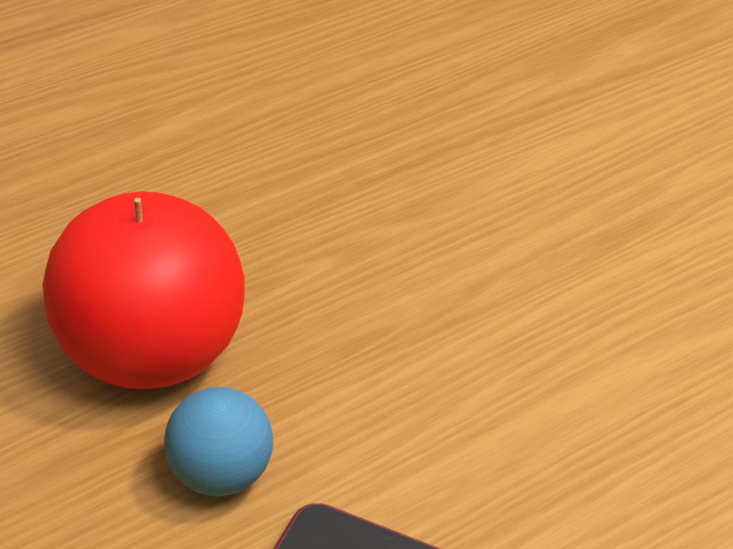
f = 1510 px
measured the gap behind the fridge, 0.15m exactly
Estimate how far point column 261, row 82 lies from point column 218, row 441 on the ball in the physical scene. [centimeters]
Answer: 26.4
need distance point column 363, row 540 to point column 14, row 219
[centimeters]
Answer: 23.3
